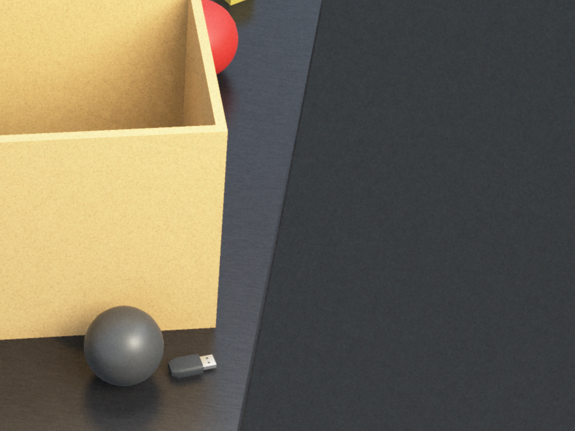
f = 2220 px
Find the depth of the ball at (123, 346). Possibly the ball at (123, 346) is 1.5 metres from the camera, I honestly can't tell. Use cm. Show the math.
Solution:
True size: about 6.5 cm
Edges: (84, 345), (163, 345)
Size in pixels = 163 - 84 = 79 px
Depth = focal length * true size / size in pixels = 2220 * 6.5 / 79 = 182.7 cm
